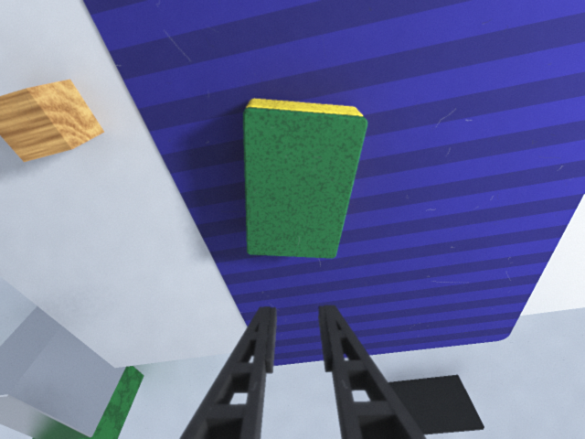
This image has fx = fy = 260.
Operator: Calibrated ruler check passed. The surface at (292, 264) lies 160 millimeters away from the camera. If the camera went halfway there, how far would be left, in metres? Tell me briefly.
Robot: That would be 0.08 m.
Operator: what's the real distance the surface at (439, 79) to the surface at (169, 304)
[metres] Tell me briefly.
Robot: 0.199 m
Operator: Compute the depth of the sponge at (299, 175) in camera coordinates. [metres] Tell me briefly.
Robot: The depth is 0.104 m.
